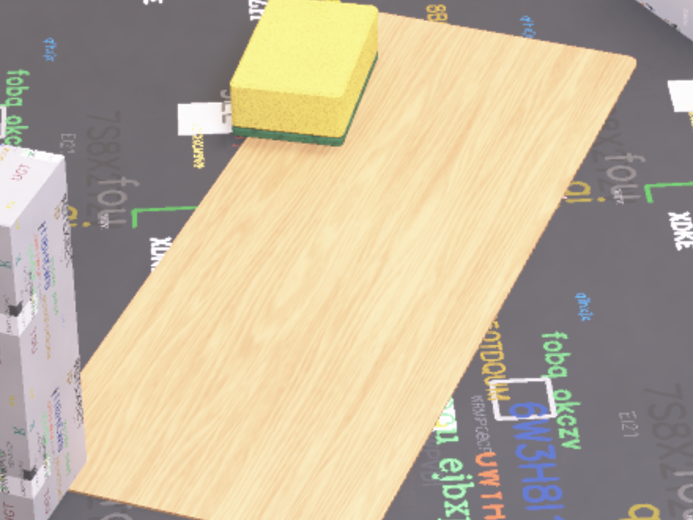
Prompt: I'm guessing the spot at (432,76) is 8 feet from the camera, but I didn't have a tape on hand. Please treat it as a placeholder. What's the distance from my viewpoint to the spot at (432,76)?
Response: 7 feet.

